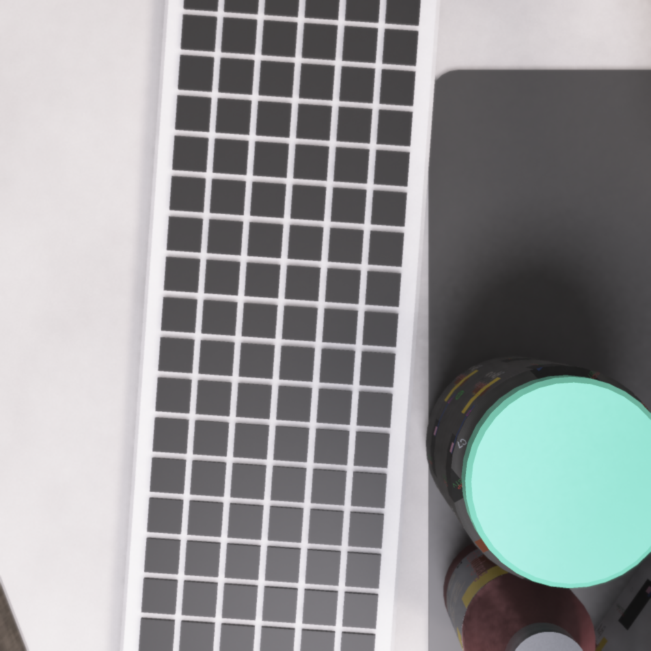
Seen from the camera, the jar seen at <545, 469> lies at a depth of 41 cm.
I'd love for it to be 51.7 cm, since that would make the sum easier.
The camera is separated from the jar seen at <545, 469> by 41 cm.
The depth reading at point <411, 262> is 53.2 cm.
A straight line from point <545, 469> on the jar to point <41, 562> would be 26.5 cm long.
